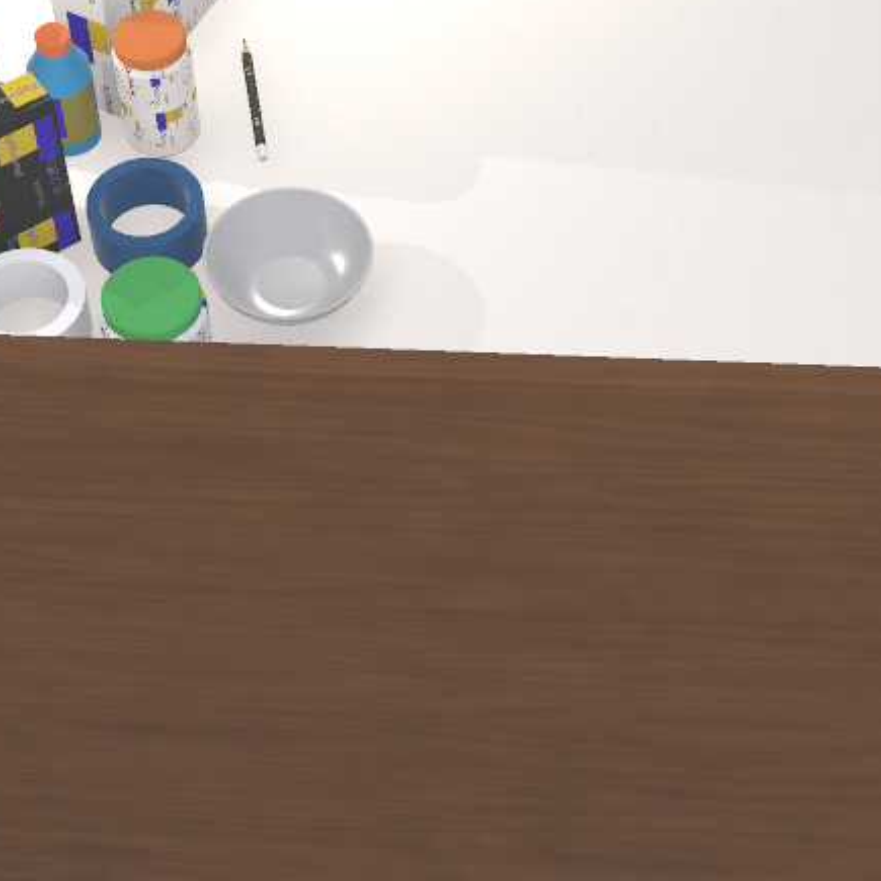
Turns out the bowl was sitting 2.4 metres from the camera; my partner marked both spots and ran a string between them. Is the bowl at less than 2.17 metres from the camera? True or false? false
